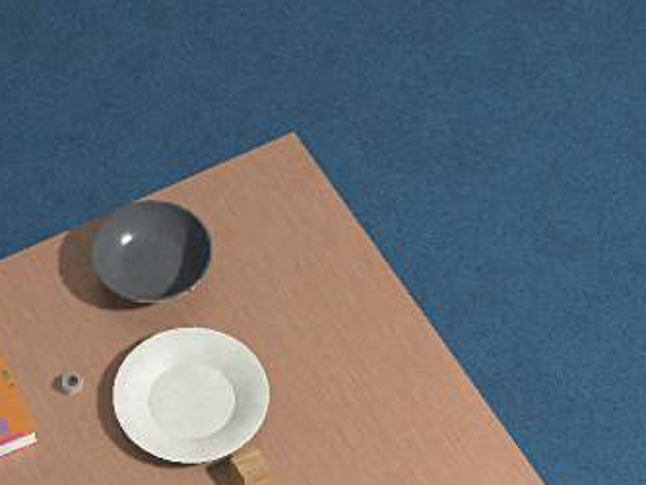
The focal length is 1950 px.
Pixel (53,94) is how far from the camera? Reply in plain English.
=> The camera is 2.96 meters from pixel (53,94).
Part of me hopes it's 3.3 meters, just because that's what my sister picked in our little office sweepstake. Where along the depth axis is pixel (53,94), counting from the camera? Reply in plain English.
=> 2.96 meters.
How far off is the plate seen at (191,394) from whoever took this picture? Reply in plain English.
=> 1.96 meters, roughly.
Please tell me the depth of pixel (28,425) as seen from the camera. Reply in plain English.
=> I'd estimate 1.91 meters.
